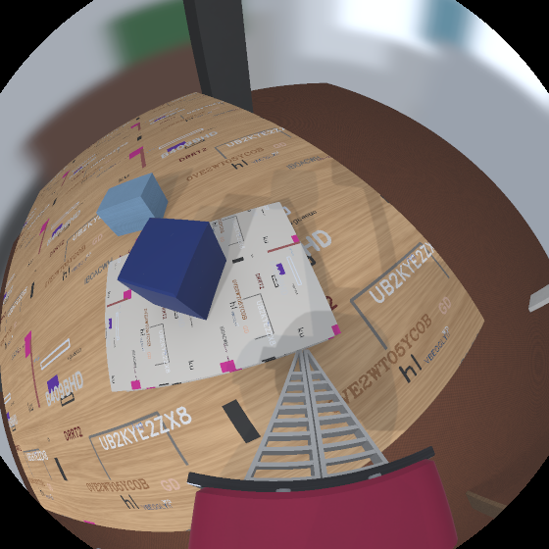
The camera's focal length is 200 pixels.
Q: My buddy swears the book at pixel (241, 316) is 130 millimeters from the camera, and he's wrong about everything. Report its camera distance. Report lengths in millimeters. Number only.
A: 132
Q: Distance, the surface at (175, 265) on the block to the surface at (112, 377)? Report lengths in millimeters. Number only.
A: 116
